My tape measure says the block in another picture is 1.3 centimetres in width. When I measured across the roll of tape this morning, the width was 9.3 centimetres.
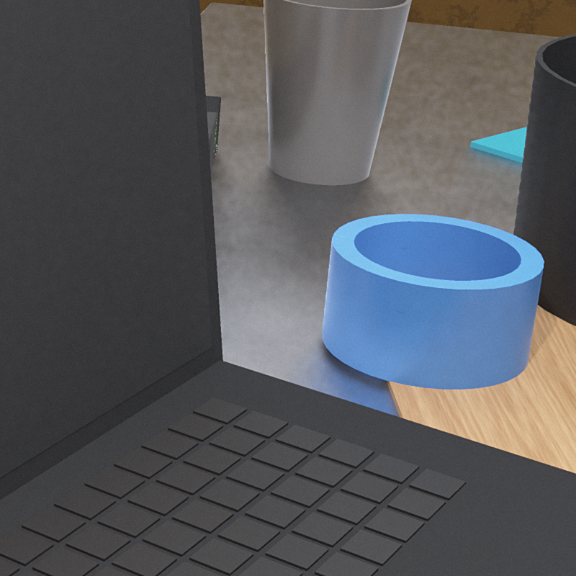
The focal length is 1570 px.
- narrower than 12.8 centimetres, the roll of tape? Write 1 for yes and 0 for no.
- 1
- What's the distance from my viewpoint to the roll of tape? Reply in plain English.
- The depth of the roll of tape is 68.3 centimetres.
